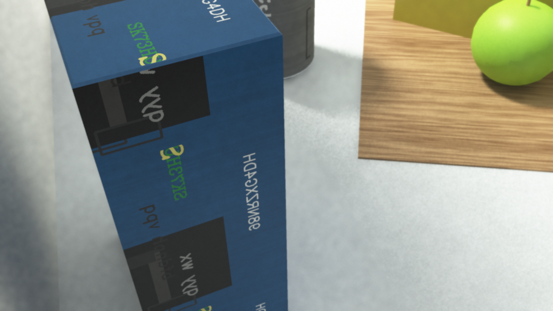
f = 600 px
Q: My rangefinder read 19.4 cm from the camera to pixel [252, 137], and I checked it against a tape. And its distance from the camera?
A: 19.4 cm.
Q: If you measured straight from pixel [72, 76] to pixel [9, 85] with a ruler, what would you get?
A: Approx. 15.7 cm.
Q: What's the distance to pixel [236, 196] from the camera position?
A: Approx. 20.9 cm.
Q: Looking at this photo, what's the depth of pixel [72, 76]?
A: Approx. 15.9 cm.
